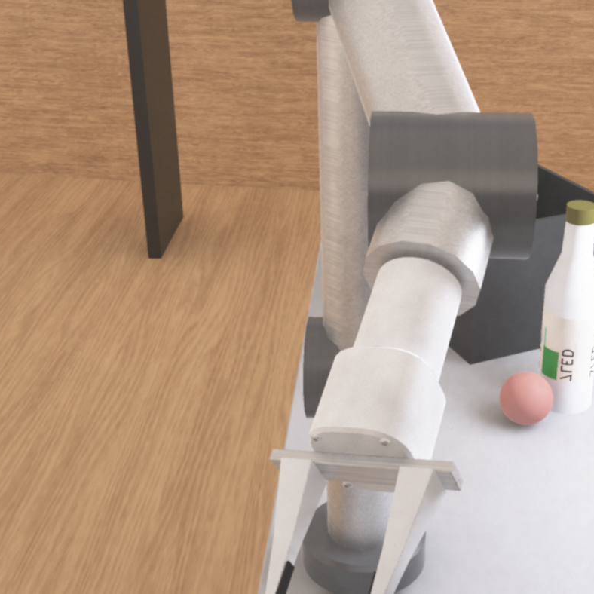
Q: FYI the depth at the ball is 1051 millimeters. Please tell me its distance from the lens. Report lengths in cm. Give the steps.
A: Distance = 105.1 cm, as given
No estimate is needed, so the answer is 105.1 cm.
